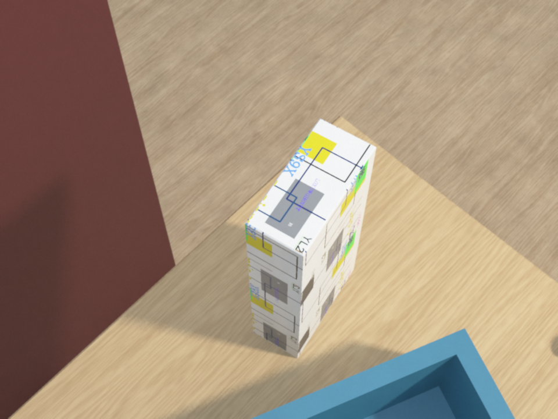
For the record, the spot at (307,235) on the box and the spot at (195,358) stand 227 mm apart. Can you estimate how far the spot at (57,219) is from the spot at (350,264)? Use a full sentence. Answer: A straight line from the spot at (350,264) to the spot at (57,219) would be 756 mm long.
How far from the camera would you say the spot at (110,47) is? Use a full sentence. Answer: The camera depth at the spot at (110,47) is 1198 mm.
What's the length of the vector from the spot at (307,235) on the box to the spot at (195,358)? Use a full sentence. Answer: Between the spot at (307,235) on the box and the spot at (195,358), the distance is 227 mm.
